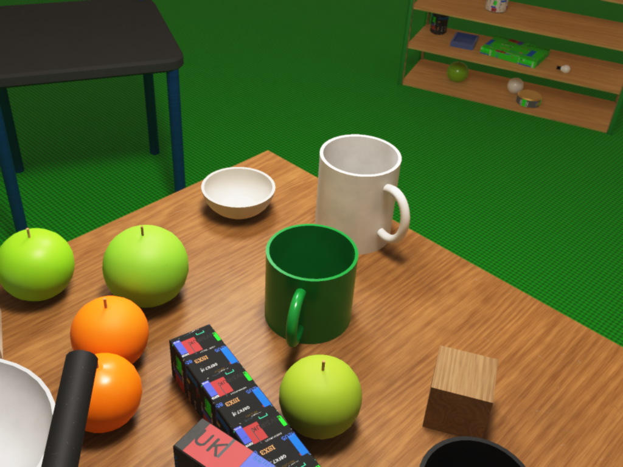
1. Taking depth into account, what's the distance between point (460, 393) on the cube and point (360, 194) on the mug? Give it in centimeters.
24.9 cm
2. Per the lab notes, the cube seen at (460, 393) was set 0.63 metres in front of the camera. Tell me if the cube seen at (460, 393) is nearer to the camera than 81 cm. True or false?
True
